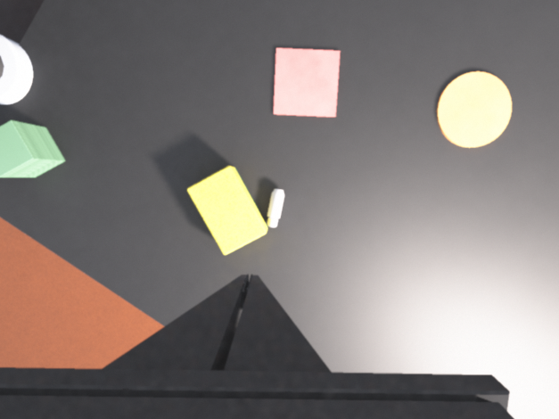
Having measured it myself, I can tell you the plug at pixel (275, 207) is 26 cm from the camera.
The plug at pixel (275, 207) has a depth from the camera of 26 cm.
